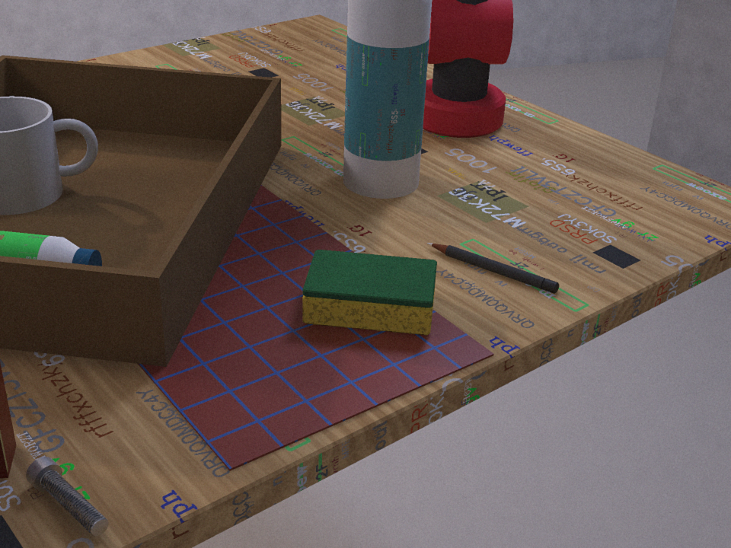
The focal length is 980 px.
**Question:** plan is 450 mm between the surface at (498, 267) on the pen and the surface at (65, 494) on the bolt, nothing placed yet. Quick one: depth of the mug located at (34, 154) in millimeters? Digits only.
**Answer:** 868

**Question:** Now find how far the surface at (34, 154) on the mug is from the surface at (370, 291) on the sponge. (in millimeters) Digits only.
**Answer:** 346

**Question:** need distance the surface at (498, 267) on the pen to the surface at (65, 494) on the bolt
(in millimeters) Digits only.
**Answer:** 408

